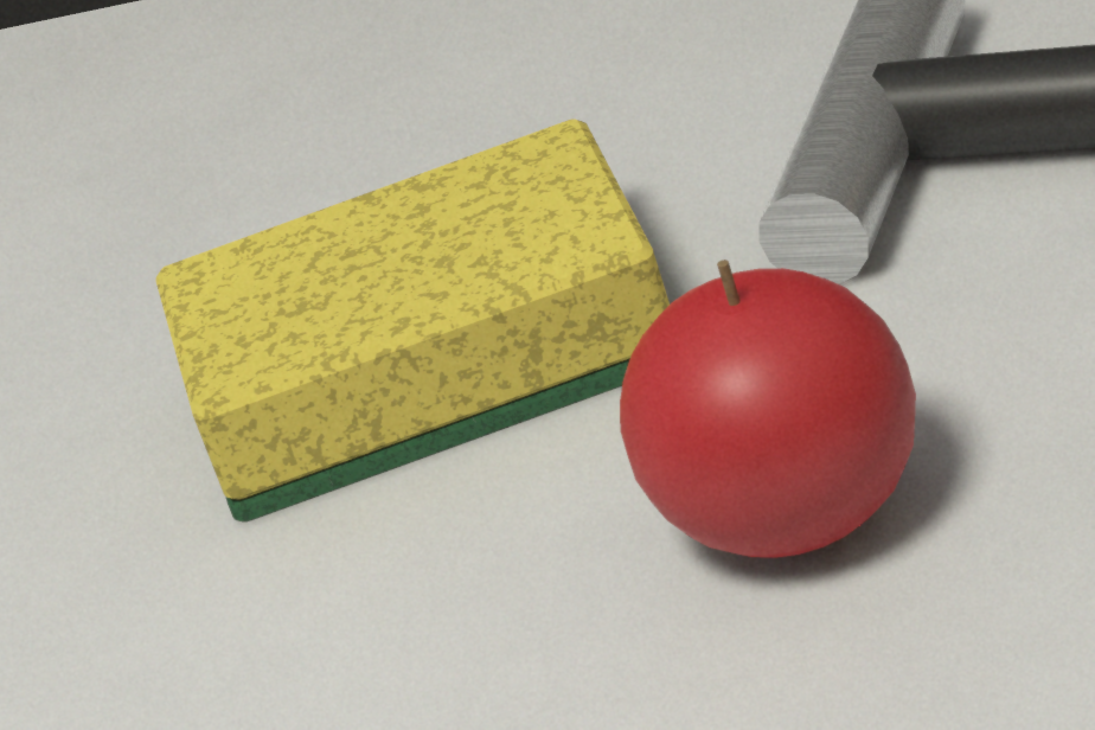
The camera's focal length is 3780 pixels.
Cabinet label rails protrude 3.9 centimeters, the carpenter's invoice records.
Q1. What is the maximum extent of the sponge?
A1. 11.3 centimeters

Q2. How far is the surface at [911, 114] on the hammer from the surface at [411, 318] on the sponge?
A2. 13.7 centimeters

